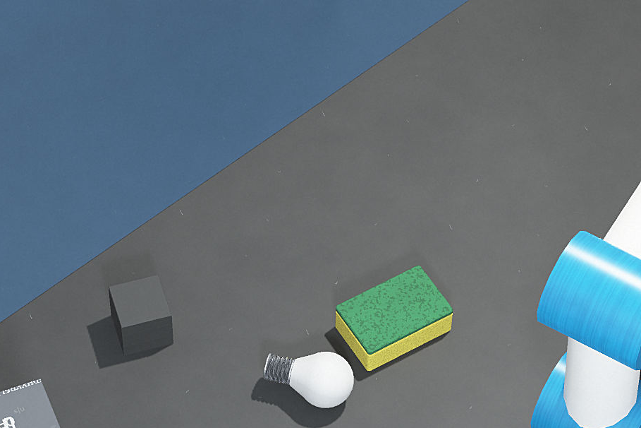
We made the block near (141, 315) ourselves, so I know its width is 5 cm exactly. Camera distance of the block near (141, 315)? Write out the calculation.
Actual size ≈ 5.0 cm (given)
Endpoints: (113, 321), (169, 308)
Size in the image = √((169 - 113)² + (321 - 308)²) = 57 px
Focal length ≈ 2510 px
Depth = focal length · actual size / size in the image = 2510 · 5.0 / 57 = 220.2 cm
